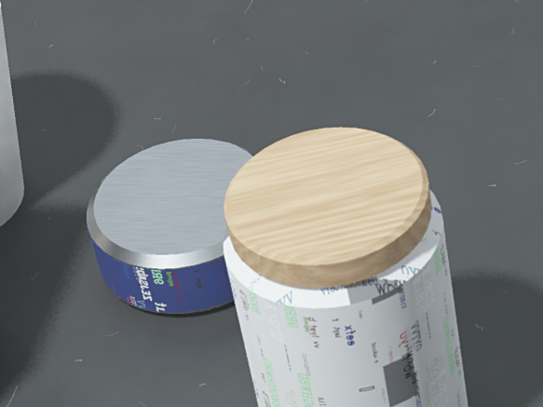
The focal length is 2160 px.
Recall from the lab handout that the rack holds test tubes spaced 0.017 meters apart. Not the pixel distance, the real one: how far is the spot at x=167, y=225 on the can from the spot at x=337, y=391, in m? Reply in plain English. My estimate is 0.161 meters.
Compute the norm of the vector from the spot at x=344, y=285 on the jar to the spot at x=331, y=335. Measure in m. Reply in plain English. It comes to 0.021 meters.
